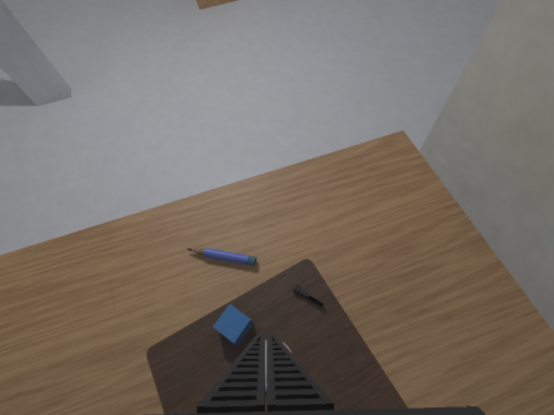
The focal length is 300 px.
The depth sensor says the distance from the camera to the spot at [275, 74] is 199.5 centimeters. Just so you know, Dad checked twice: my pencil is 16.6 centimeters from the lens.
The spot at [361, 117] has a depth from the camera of 177.1 centimeters.
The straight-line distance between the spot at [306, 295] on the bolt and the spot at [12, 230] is 171.6 centimeters.
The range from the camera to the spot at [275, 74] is 199.5 centimeters.
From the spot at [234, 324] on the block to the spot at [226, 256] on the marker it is 12.1 centimeters.
